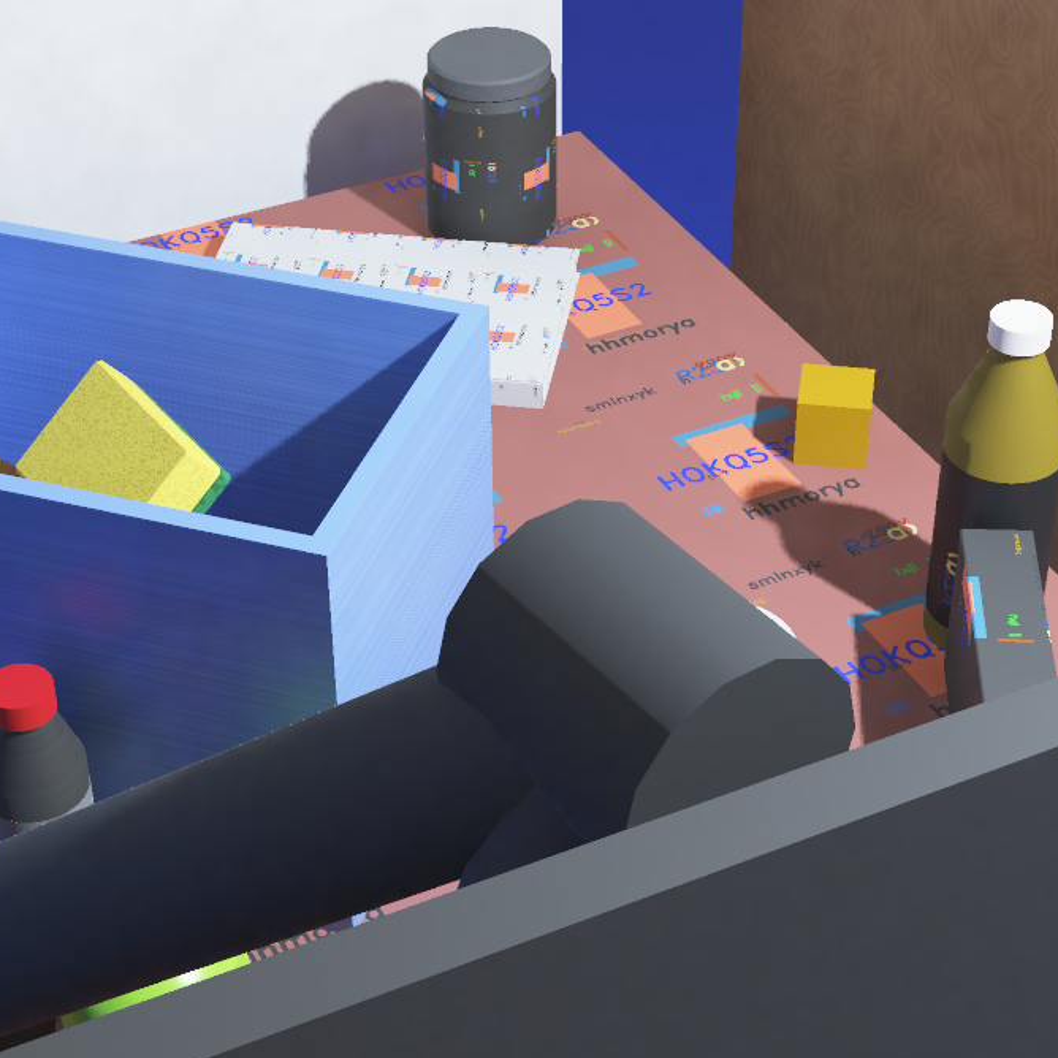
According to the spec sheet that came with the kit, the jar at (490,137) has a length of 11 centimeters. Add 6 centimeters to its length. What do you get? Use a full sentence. That comes to 17 centimeters.
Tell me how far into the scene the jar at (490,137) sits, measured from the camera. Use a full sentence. The depth at the jar at (490,137) is 131.9 centimeters.
